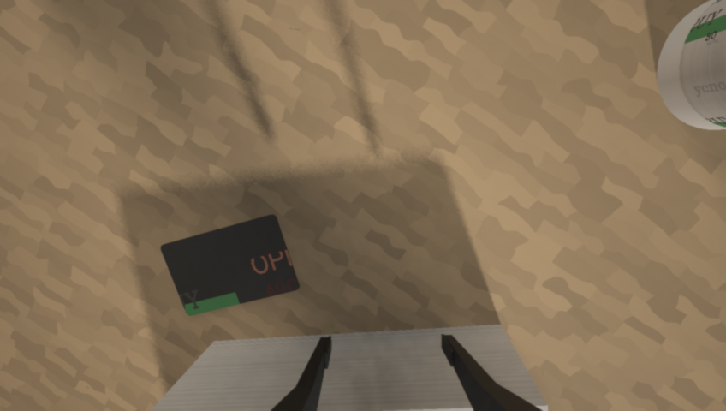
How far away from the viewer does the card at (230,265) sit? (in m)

0.23 m

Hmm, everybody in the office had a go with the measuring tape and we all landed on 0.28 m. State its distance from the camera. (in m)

0.28 m

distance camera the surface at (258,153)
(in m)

0.26 m

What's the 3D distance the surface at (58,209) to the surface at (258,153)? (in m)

0.18 m

